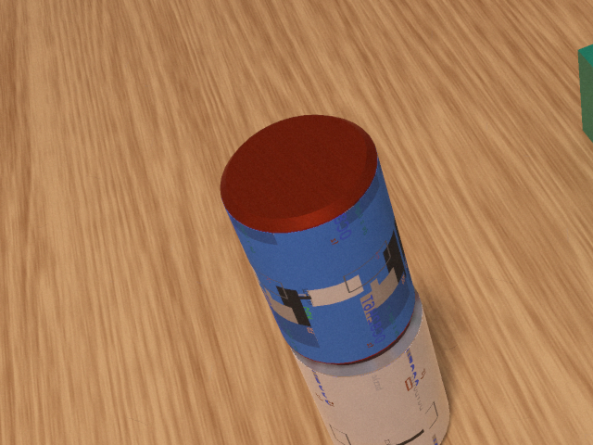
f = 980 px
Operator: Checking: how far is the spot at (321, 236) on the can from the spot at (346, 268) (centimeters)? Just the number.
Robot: 2.6
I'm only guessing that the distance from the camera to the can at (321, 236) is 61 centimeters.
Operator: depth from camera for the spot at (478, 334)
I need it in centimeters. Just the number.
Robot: 62.2
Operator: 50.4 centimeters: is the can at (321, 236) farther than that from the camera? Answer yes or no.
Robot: No
